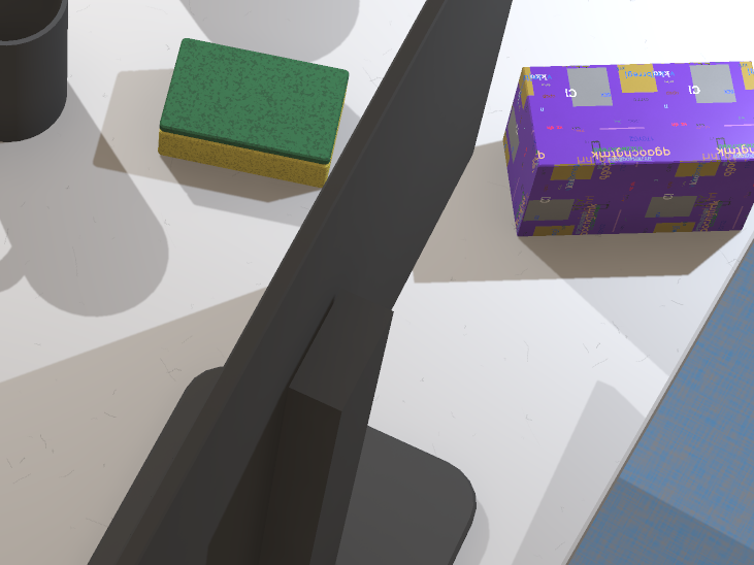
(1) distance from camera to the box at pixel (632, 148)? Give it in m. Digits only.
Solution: 1.4
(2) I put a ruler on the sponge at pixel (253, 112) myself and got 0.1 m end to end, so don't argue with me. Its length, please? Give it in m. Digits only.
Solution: 0.1
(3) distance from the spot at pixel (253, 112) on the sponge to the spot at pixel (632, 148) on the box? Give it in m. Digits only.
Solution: 0.2
